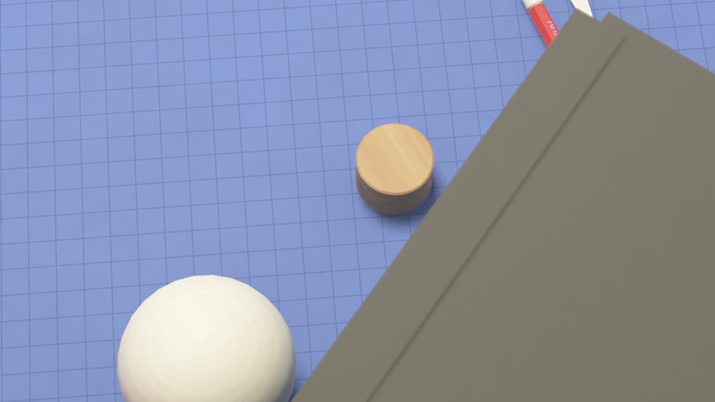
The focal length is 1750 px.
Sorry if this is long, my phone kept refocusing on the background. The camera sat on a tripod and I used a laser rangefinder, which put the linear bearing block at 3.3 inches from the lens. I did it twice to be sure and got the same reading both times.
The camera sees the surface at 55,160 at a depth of 28.4 inches.
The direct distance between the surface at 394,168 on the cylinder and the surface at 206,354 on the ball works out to 4.8 inches.
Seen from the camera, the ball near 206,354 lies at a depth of 24.4 inches.
